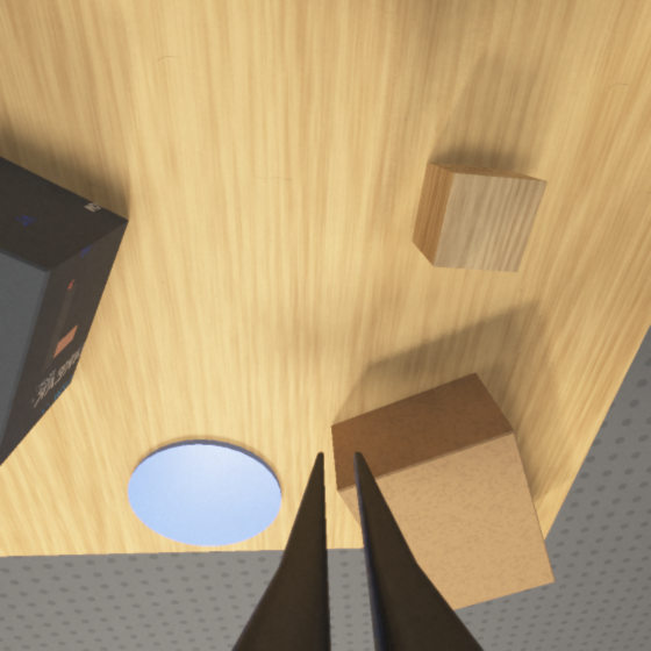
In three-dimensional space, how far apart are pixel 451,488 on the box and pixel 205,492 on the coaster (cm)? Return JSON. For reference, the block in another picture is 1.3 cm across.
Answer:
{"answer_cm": 13.8}
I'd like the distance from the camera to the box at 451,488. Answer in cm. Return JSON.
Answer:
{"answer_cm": 18.1}
